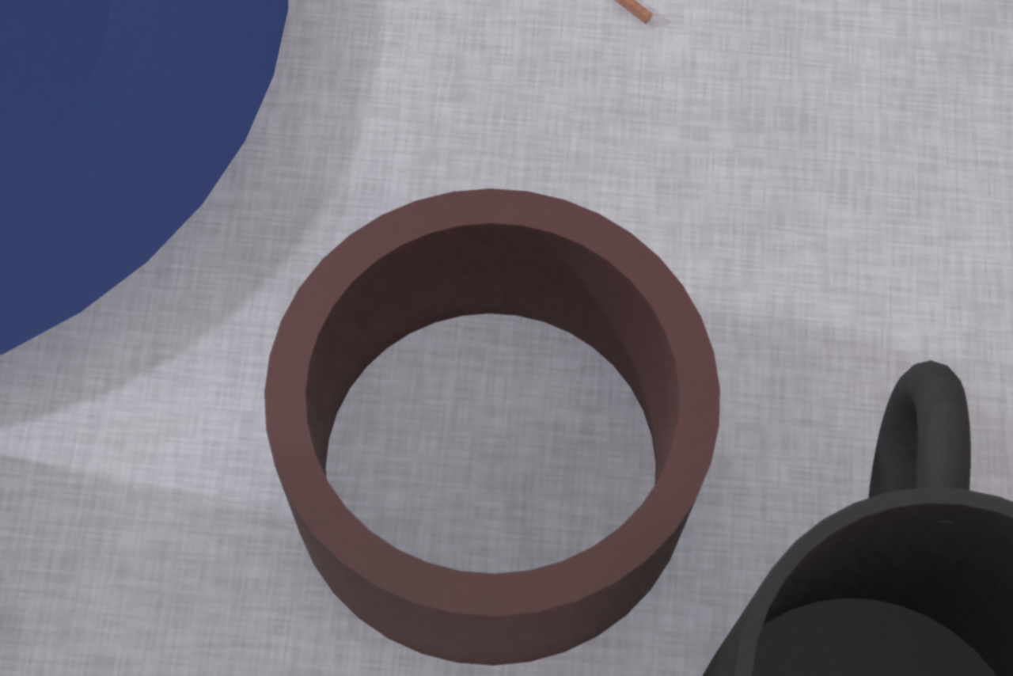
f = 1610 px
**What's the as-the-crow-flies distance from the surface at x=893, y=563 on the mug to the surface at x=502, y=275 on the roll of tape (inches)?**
4.2 in

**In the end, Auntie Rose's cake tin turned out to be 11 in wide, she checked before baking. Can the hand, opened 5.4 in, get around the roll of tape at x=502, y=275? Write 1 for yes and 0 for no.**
1

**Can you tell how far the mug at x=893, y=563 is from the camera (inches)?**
12.9 in

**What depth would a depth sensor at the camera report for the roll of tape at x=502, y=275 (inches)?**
14.4 in

